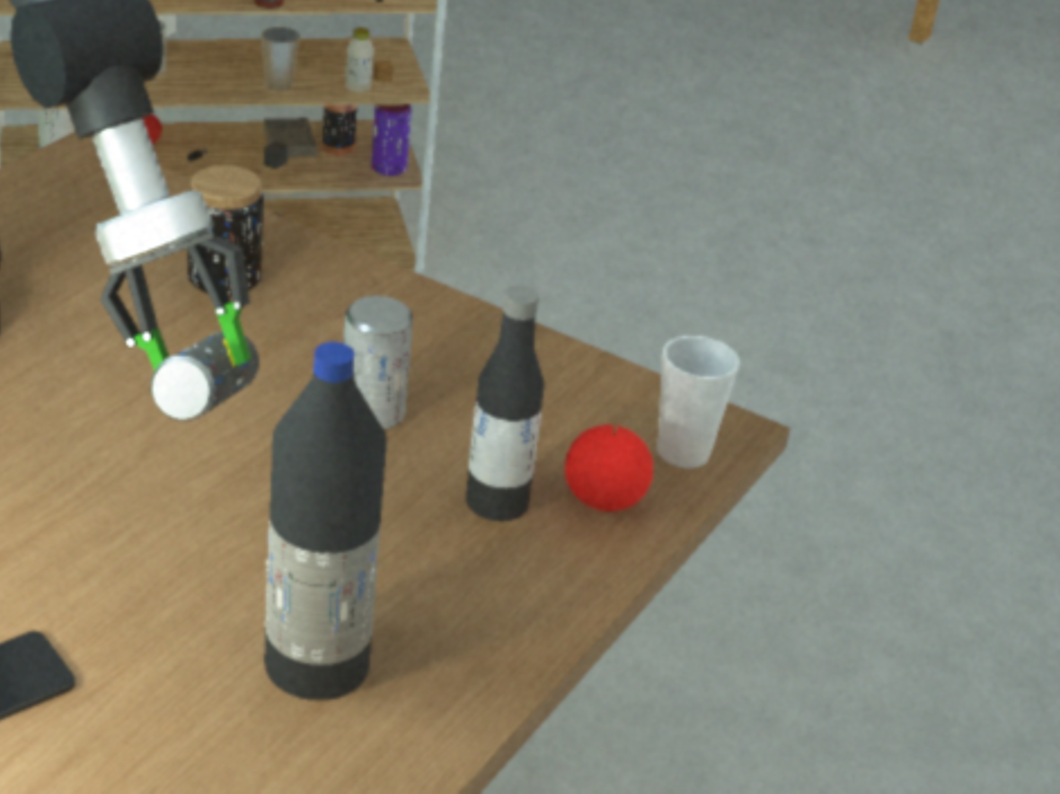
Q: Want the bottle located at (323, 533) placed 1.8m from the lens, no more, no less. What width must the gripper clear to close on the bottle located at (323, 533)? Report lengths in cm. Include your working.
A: Depth ≈ 137.0 cm
Edges: (269, 517), (379, 526)
Span in the image = sqrt((379 - 269)^2 + (526 - 517)^2) = 110 px
Focal length ≈ 1770 px
Actual span = depth * span in the image / focal length = 137.0 * 110 / 1770 = 8.5 cm
